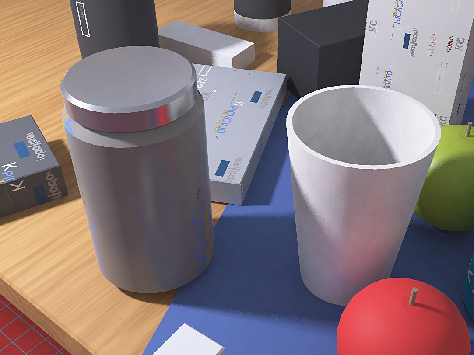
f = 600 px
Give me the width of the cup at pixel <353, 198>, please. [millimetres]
It measures about 69 millimetres.
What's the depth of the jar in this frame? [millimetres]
It's about 303 millimetres away.
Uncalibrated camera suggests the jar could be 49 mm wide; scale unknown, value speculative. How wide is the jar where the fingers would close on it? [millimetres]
Around 72 millimetres across.
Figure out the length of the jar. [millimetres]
It's 145 millimetres long.
